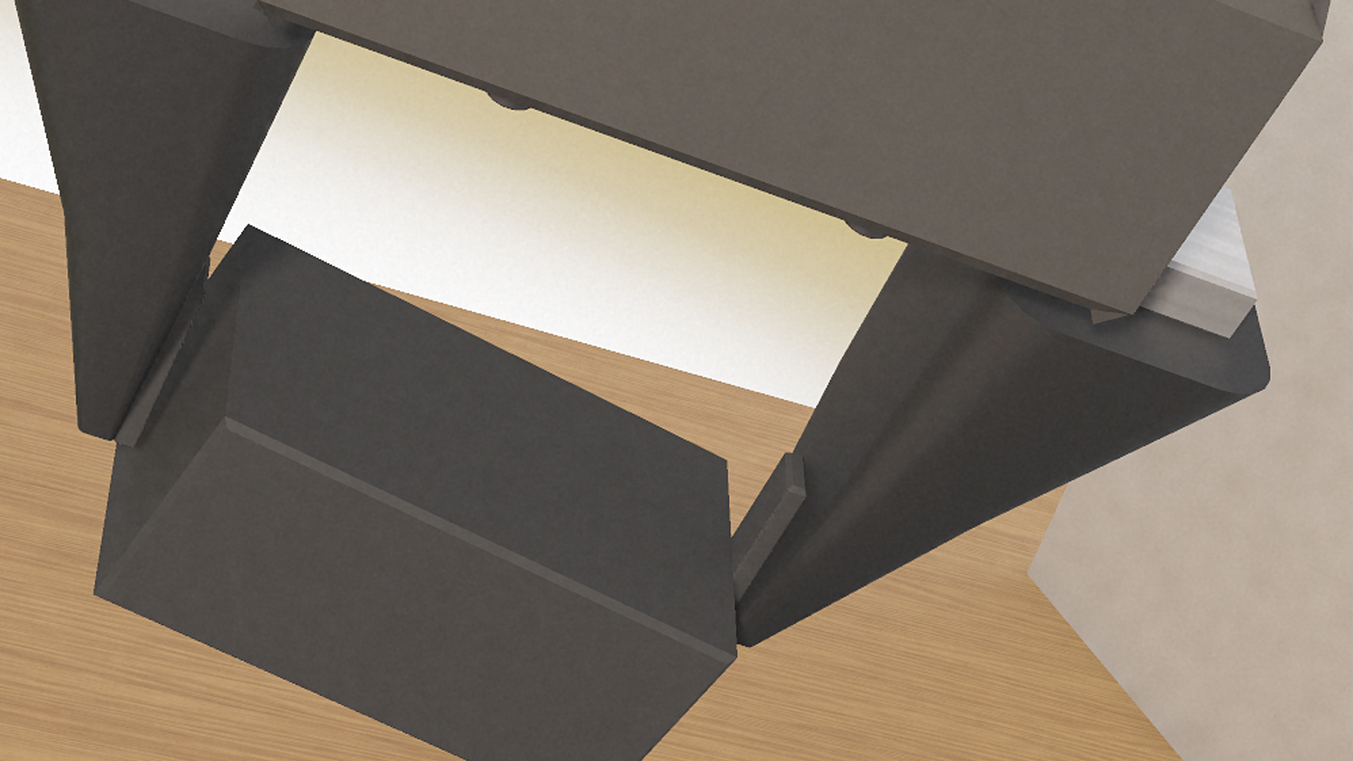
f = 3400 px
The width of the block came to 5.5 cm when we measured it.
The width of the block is 5.5 cm.
